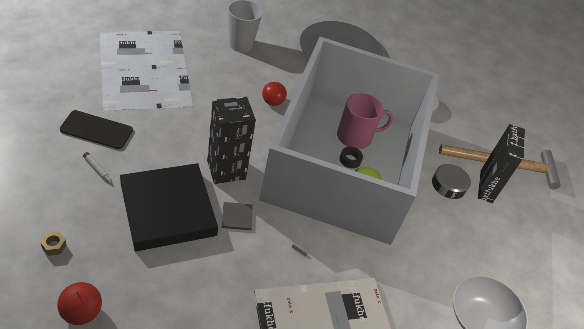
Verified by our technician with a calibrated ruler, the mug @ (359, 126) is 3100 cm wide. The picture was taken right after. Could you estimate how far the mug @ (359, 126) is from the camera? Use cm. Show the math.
3100 cm can't be right, so I'll go by the picture.
Real size ≈ 13.2 cm
Edges: (339, 139), (379, 101)
Apparent size = √((379 - 339)² + (139 - 101)²) = 55 px
Focal length ≈ 600 px
Depth = focal length · real size / apparent size = 600 · 13.2 / 55 = 144.0 cm
